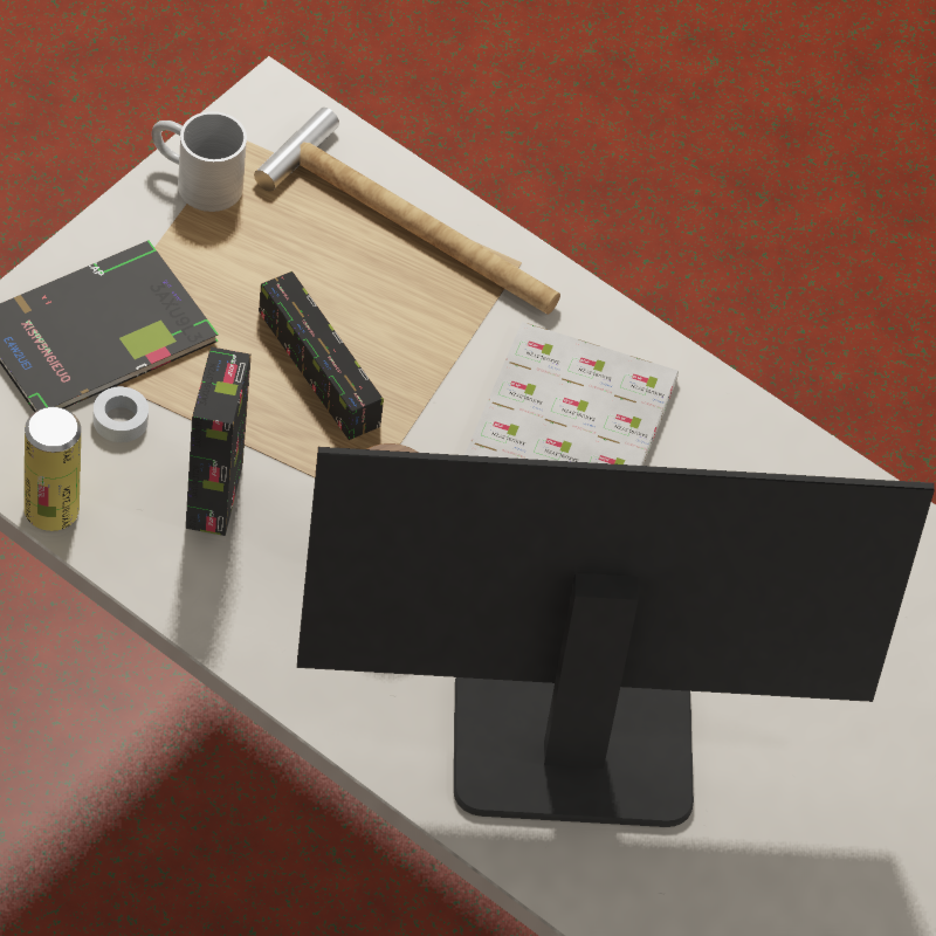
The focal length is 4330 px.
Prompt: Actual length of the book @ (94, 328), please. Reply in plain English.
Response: The true length of the book @ (94, 328), not its pixel size, is 0.7 ft.

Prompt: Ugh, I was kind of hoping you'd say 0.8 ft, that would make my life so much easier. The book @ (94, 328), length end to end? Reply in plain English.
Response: Along its longest axis, the book @ (94, 328) measures 0.7 ft.

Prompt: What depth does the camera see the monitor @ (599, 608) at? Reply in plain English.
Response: The camera sees the monitor @ (599, 608) at a depth of 12.4 ft.

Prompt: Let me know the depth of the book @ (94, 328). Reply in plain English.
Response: The camera sees the book @ (94, 328) at a depth of 14 ft.

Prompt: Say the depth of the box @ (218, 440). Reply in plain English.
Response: Relative to the camera, the box @ (218, 440) sits at a depth of 13.2 ft.

